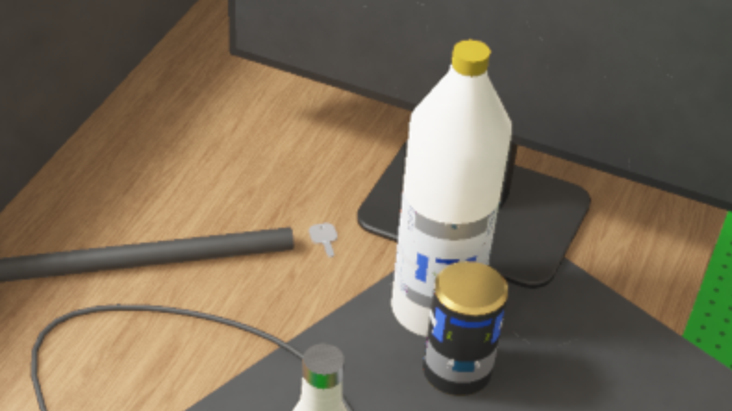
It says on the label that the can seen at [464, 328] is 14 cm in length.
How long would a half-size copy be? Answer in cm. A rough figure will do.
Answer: 7 cm
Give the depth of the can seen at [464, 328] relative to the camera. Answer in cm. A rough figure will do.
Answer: Around 122 cm
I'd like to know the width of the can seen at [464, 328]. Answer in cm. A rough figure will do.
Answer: Around 7 cm
